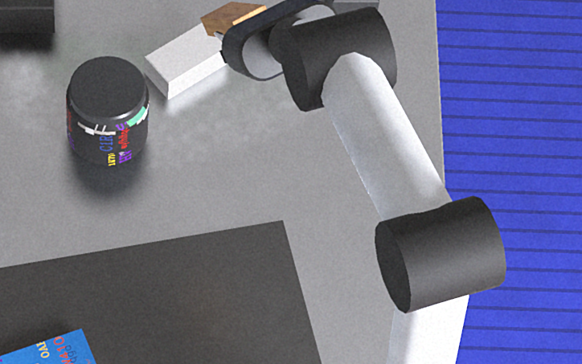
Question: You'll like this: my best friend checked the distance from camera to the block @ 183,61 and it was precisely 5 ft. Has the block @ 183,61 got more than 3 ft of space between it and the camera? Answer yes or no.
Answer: yes

